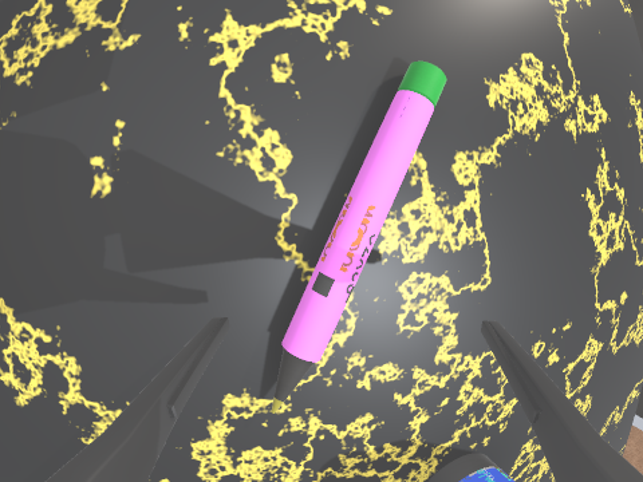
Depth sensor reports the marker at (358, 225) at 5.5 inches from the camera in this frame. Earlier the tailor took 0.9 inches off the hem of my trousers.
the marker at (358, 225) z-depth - 5.5 inches.
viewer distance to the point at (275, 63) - 5.4 inches.
